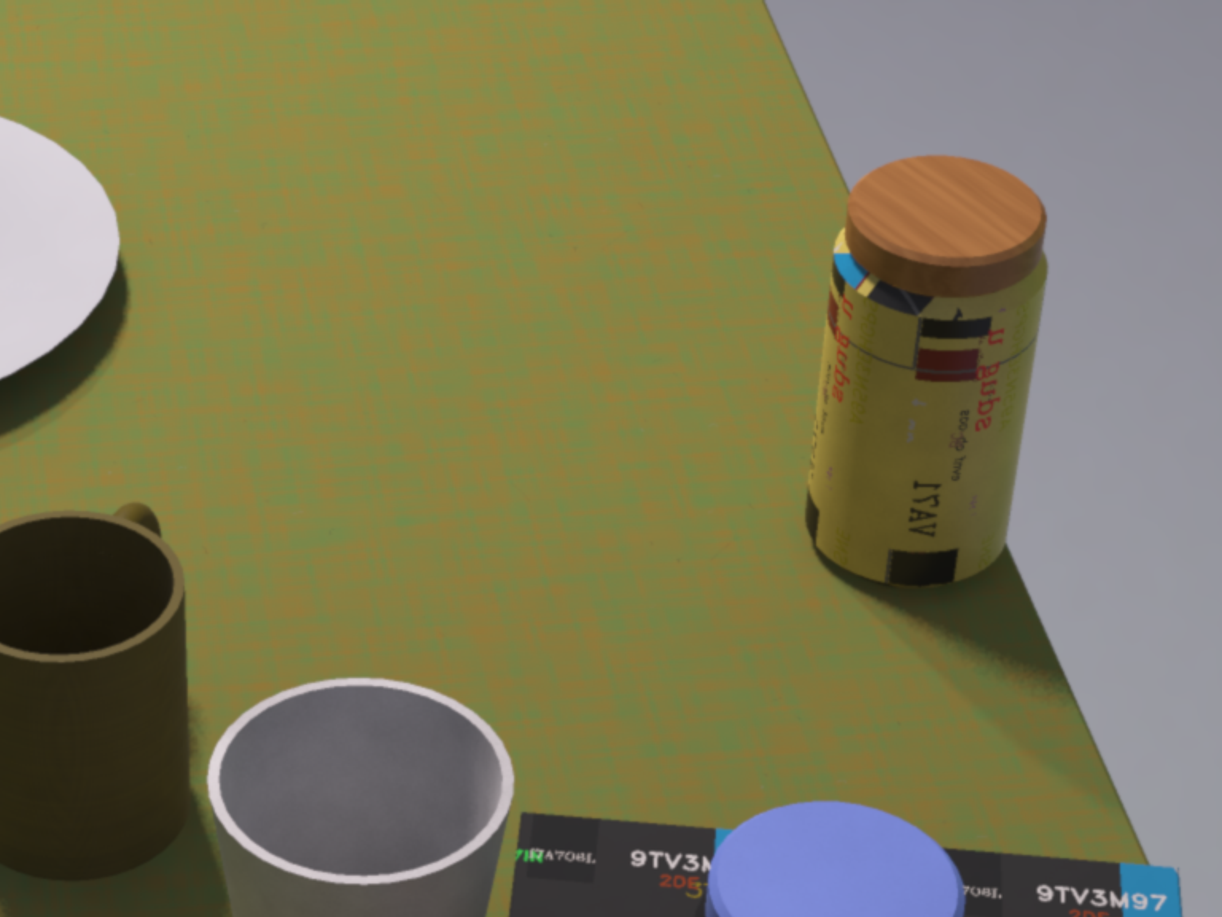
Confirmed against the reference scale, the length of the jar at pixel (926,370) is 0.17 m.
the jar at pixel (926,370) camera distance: 1.386 m.
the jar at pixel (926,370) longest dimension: 0.17 m.
